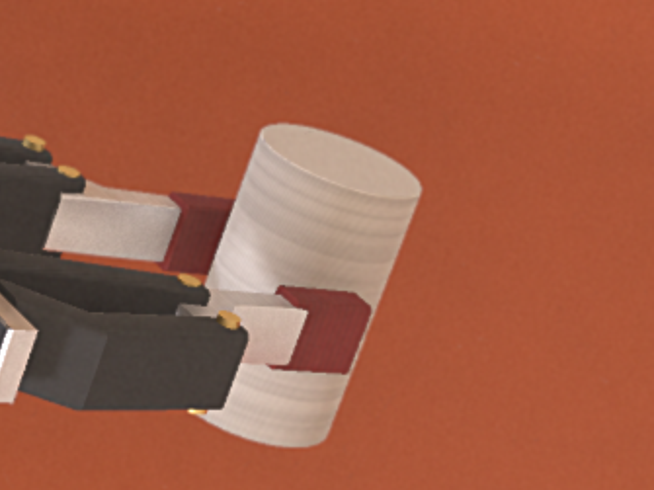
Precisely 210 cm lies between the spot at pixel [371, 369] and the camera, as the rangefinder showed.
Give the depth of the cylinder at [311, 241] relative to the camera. 72 cm.
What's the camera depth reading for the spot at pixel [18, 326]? That's 63 cm.
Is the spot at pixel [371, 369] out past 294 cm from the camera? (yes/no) No.
